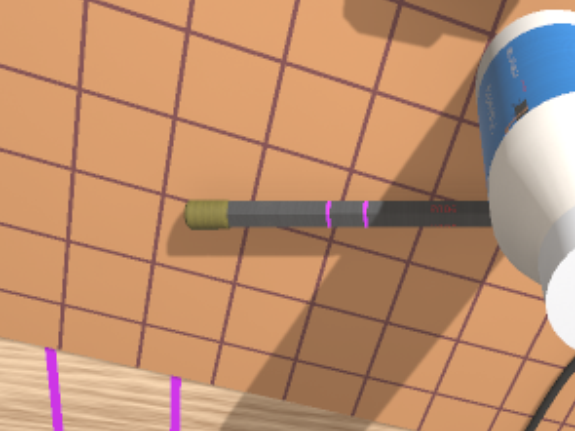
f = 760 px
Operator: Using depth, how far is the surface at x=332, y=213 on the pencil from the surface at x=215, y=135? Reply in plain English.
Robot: Straight-line distance, the surface at x=332, y=213 on the pencil to the surface at x=215, y=135: 4.4cm.
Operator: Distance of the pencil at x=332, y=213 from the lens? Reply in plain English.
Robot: The camera depth at the pencil at x=332, y=213 is 25.1cm.
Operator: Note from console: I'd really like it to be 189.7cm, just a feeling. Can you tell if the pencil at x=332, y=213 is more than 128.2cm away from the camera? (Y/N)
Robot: N
